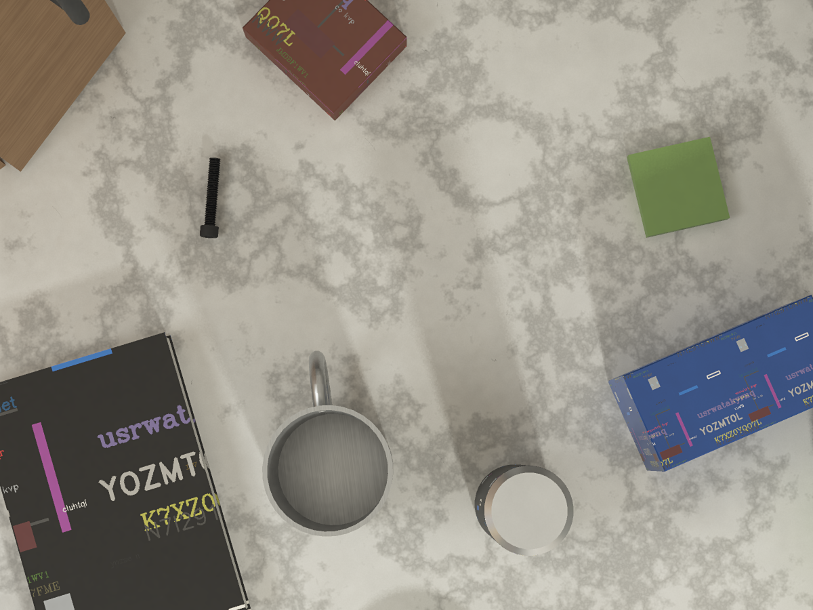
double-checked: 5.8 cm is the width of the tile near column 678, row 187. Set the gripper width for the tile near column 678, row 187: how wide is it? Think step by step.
Actual size = 5.8 cm (from the question)
Answer: 5.8 cm
